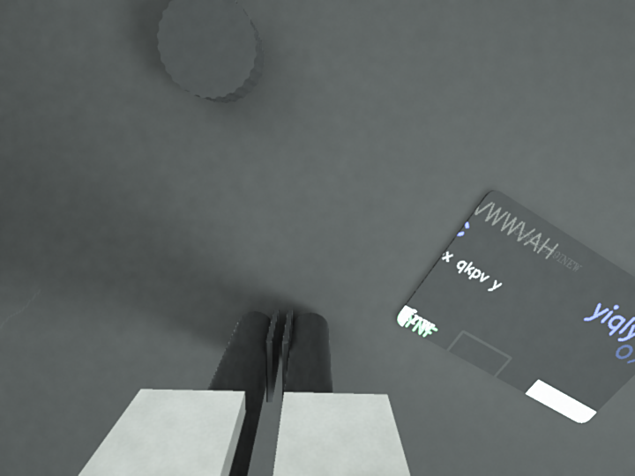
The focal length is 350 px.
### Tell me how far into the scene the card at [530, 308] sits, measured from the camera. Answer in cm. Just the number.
11.7

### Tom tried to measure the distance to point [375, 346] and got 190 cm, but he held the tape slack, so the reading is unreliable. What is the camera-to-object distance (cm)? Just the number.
12.4

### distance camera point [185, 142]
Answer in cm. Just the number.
10.4

